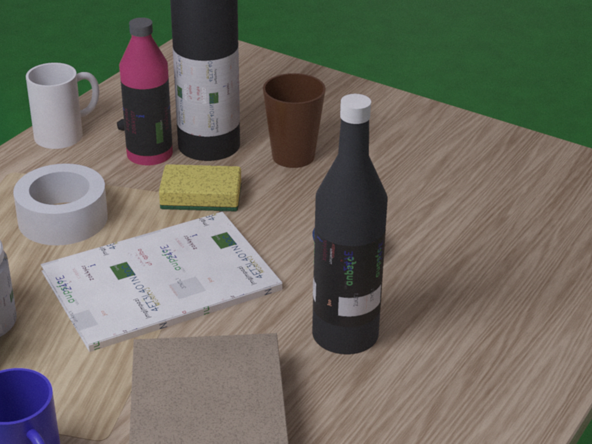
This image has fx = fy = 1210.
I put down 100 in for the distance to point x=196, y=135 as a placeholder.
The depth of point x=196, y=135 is 65 in.
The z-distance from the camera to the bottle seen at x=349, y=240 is 49 in.
